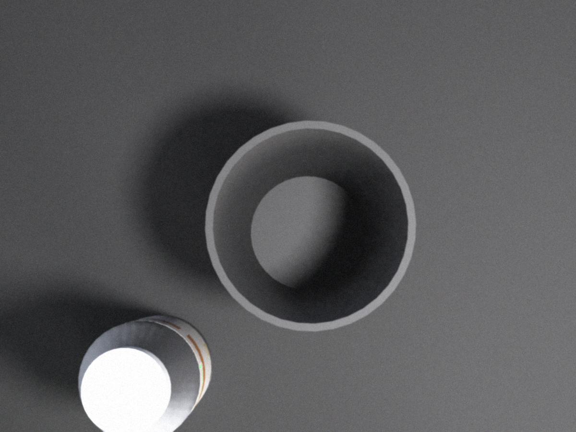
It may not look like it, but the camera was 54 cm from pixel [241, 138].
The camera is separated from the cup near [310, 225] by 53.5 cm.
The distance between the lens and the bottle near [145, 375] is 41.2 cm.
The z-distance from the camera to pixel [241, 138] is 54 cm.
